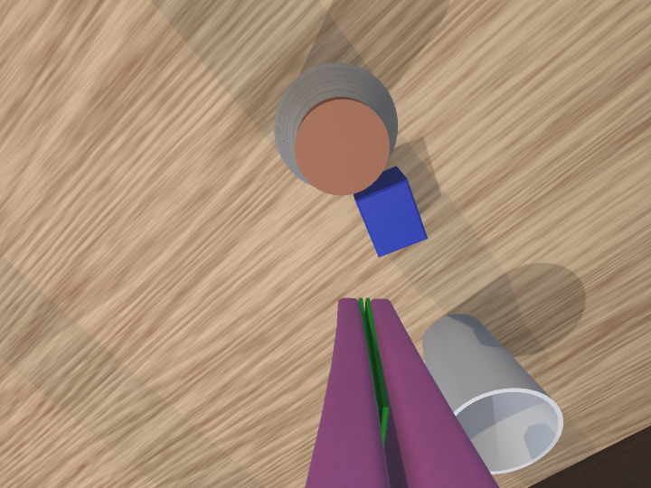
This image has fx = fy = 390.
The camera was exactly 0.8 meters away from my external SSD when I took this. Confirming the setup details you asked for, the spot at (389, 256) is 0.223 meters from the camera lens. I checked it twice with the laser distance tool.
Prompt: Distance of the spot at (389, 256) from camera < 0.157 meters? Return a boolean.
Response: false

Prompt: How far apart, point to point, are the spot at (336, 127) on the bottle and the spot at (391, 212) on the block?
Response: 0.095 meters

